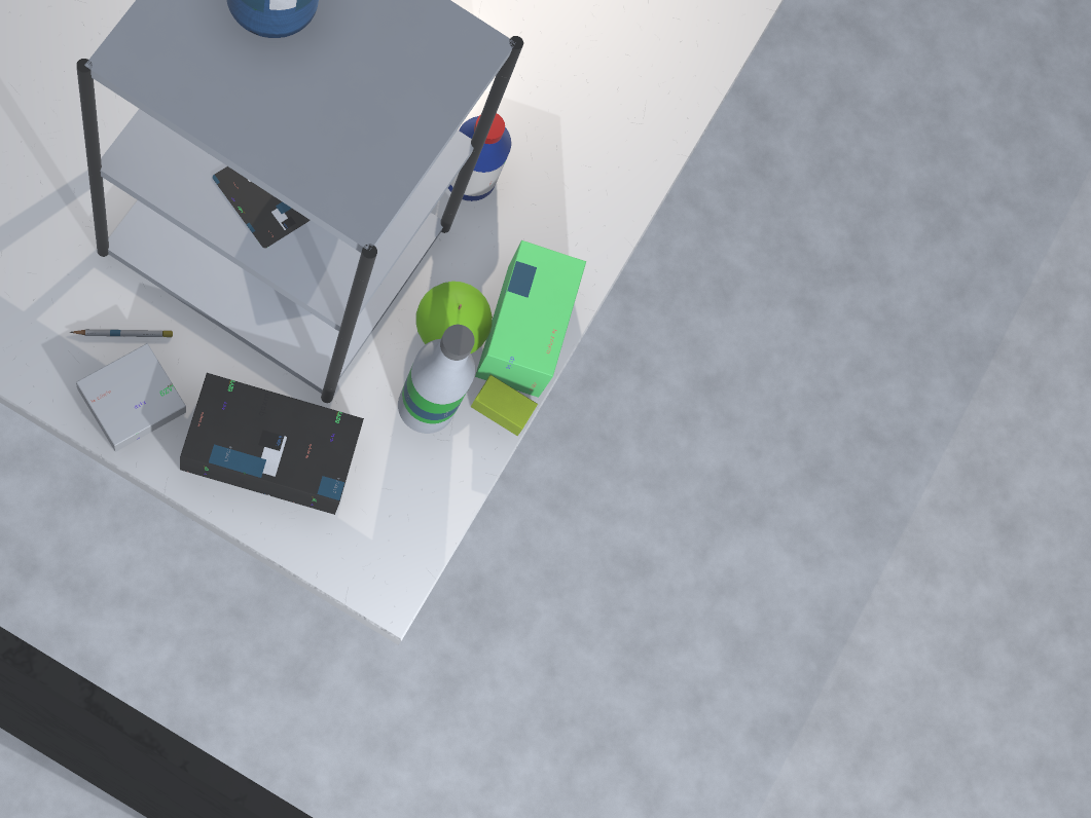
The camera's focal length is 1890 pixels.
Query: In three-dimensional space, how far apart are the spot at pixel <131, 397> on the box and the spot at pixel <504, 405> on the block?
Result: Just about 1.2 feet.
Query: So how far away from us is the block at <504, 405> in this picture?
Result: That's 6.4 feet.
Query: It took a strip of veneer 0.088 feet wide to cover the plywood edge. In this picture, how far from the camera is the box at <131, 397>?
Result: Roughly 6.2 feet from the viewpoint.
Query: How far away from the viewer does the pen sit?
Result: Somewhere near 6.3 feet.
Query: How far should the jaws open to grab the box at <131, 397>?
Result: It's about 0.3 feet across.
